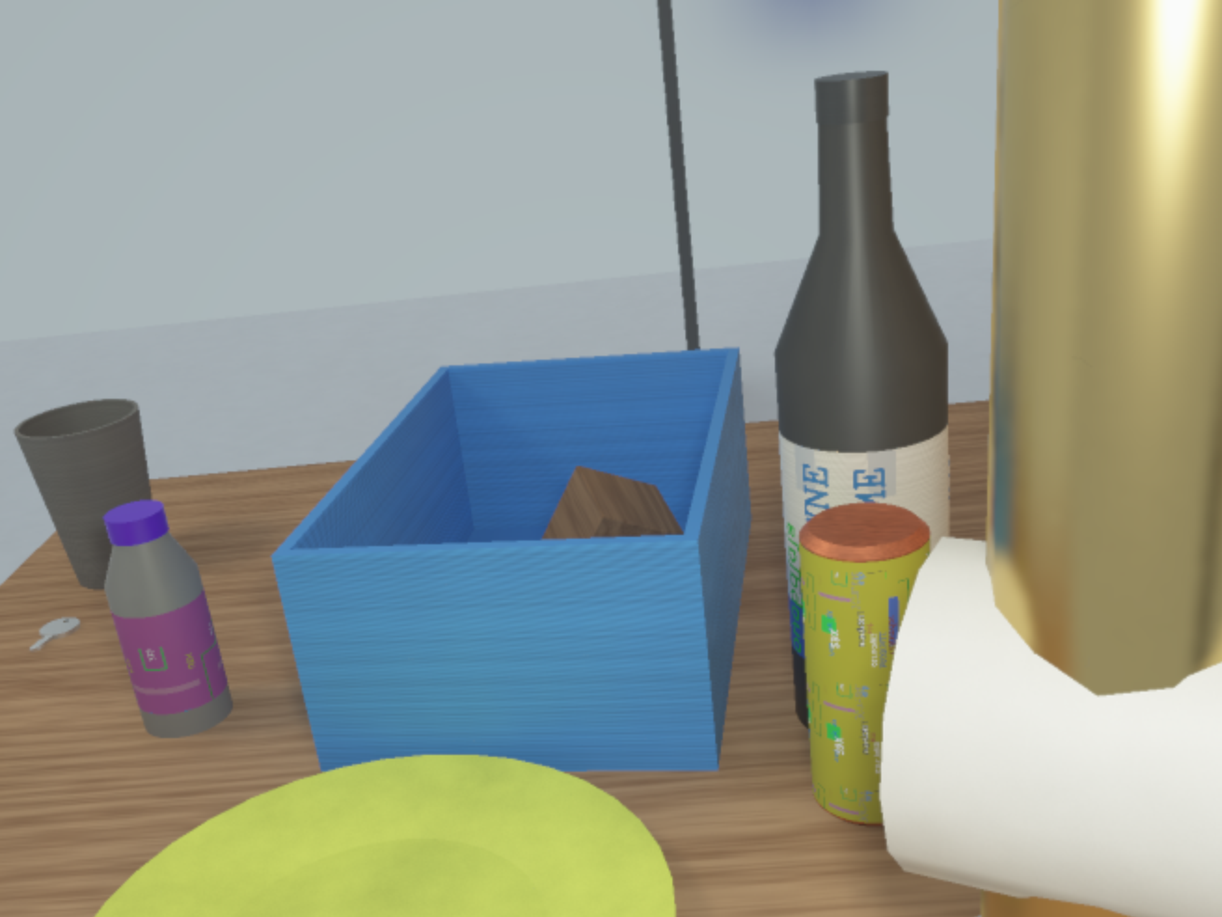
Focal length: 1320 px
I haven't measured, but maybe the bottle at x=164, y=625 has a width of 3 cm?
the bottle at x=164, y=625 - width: 5 cm
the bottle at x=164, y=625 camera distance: 68 cm
